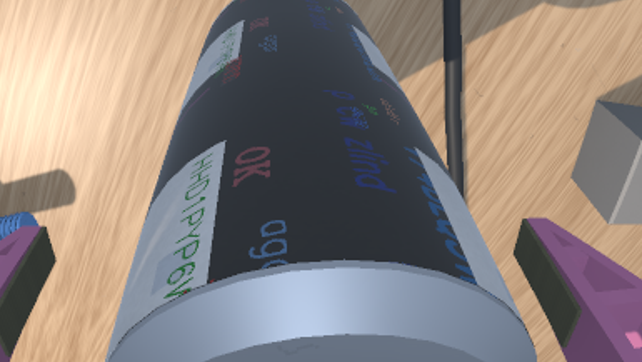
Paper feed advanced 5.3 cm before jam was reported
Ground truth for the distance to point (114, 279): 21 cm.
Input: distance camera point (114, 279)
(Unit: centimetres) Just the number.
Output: 21
